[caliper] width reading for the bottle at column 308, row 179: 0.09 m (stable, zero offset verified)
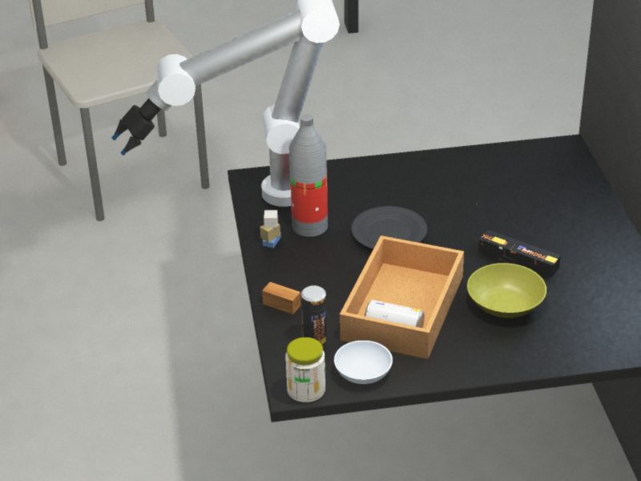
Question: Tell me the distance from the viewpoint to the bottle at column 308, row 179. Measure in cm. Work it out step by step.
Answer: Real size ≈ 9.0 cm (from the question)
Edges: (290, 175), (326, 175)
Apparent size = 326 - 290 = 36 px
Focal length ≈ 1330 px
Depth = focal length · real size / apparent size = 1330 · 9.0 / 36 = 332.5 cm
